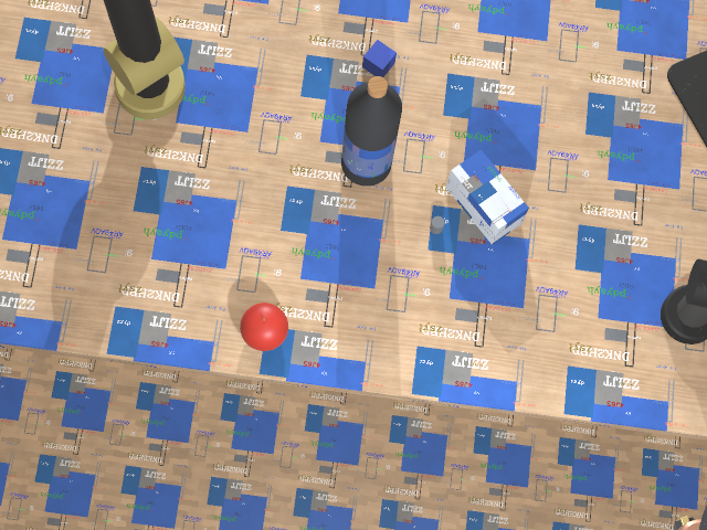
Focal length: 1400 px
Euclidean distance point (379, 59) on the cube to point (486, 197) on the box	32 centimetres
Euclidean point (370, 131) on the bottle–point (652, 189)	56 centimetres
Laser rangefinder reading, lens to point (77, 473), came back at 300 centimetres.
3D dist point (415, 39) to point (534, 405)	68 centimetres
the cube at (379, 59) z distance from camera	241 centimetres
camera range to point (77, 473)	300 centimetres
